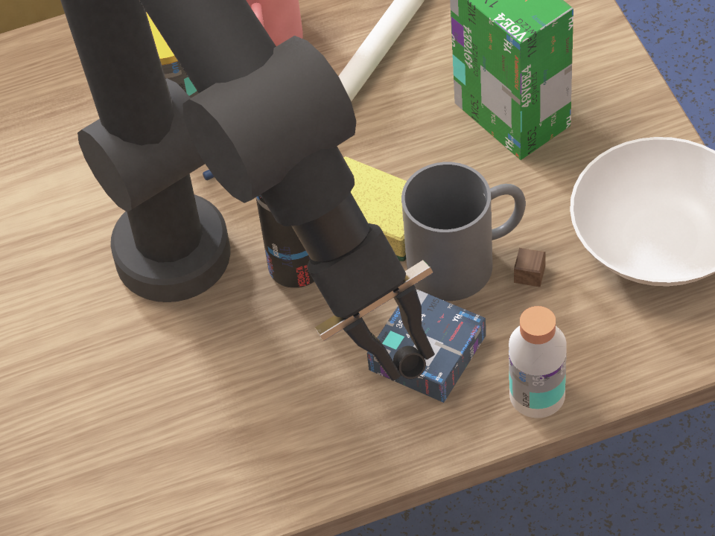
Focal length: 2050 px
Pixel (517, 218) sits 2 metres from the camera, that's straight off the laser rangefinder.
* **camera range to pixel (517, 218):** 2 metres.
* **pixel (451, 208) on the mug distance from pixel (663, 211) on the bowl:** 0.2 metres.
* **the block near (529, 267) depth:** 2 metres.
